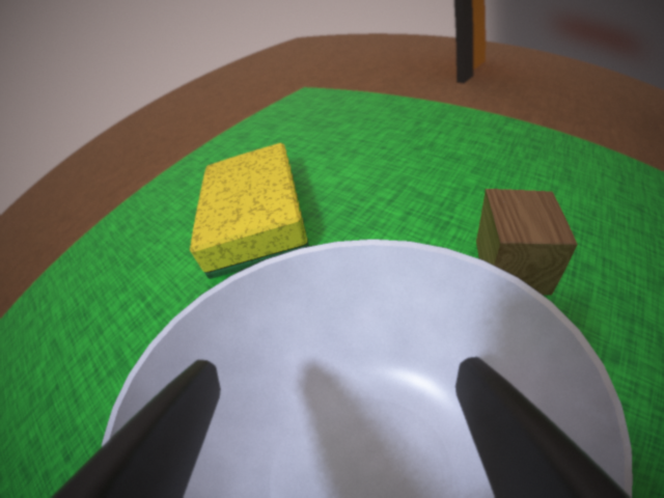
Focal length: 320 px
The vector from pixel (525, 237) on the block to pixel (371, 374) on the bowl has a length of 92 millimeters.
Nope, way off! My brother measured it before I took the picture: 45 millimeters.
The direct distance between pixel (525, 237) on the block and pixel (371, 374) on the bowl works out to 45 millimeters.
